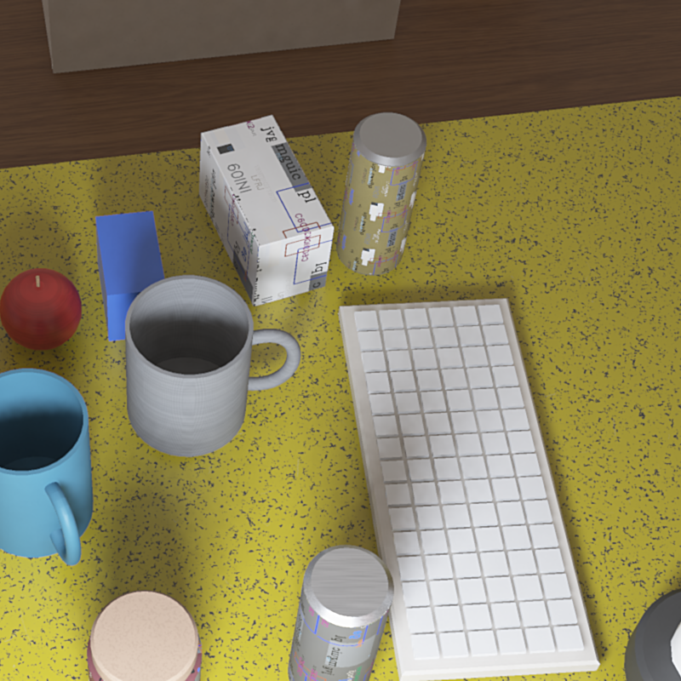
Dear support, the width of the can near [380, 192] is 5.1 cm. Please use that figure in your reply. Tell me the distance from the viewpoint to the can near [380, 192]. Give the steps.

True span ≈ 5.1 cm (as stated)
Opposite edges: (345, 188), (414, 199)
Span in pixels = sqrt((414 - 345)^2 + (199 - 188)^2) = 70 px
Focal length ≈ 1500 px
Depth = focal length * true span / span in pixels = 1500 * 5.1 / 70 = 109.3 cm
